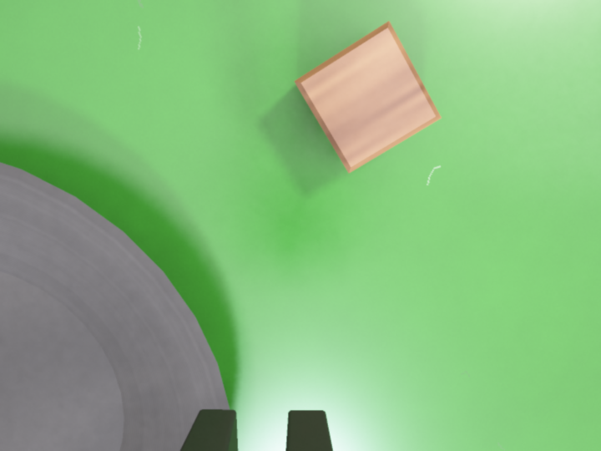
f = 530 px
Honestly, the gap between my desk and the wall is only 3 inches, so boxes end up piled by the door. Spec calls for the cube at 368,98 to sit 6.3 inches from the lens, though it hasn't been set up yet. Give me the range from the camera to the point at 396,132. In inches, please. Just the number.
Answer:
5.4
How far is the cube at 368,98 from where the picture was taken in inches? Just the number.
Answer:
5.3
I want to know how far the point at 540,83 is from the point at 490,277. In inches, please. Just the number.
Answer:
2.5
